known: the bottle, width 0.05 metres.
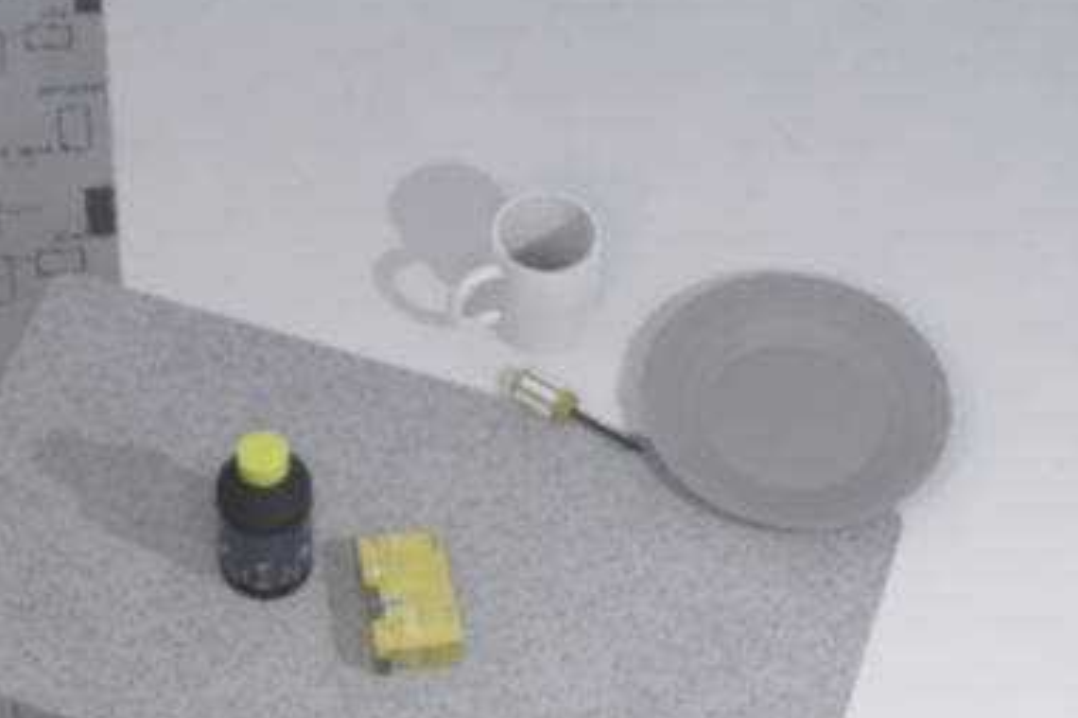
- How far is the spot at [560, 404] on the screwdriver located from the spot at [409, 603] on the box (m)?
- Approx. 0.16 metres.
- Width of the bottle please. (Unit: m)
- 0.05 metres.
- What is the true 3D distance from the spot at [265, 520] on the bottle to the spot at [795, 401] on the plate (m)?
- Approx. 0.33 metres.
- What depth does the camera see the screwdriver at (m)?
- Approx. 2.14 metres.
